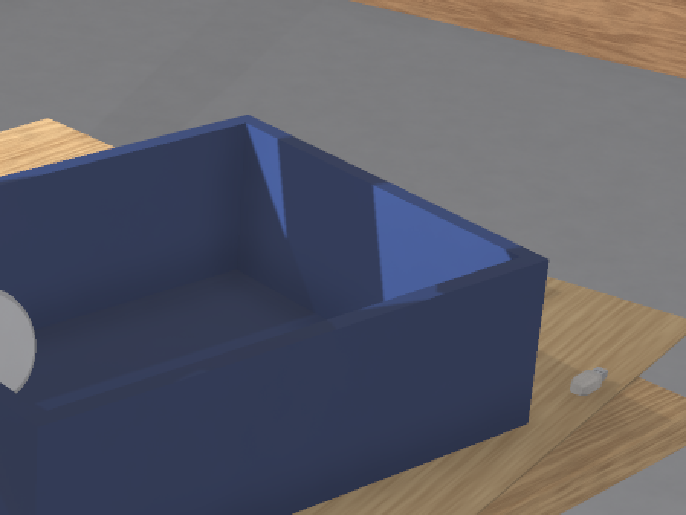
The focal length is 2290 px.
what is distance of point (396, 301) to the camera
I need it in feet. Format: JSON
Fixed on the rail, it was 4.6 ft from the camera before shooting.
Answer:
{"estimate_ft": 4.6}
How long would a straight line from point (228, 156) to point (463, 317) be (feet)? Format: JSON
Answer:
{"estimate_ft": 1}
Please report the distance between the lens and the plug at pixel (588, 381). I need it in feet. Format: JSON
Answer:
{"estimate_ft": 5.1}
